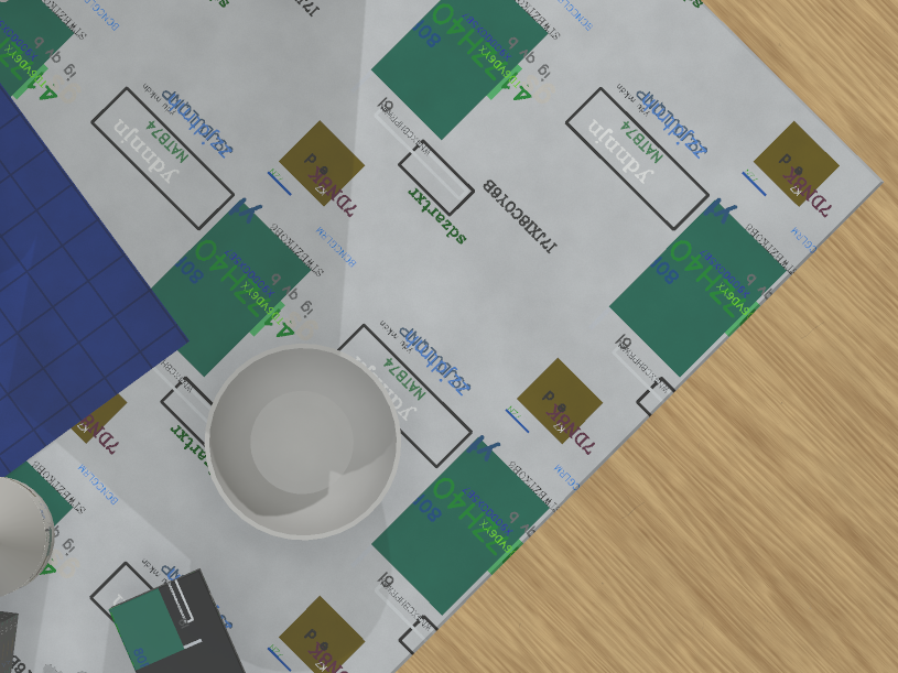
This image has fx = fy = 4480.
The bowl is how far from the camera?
291 cm from the camera.
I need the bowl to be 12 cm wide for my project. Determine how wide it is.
Approximately 13 cm.
